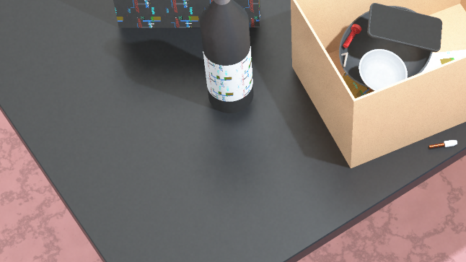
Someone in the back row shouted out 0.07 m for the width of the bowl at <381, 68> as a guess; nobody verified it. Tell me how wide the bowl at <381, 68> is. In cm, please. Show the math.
Depth ~ 228.1 cm
Edge pixels: (361, 75), (401, 59)
Span in the image = sqrt((401 - 361)**2 + (75 - 59)**2) = 43 px
Focal length ~ 1250 px
True span = depth * span in the image / focal length = 228.1 * 43 / 1250 = 7.8 cm
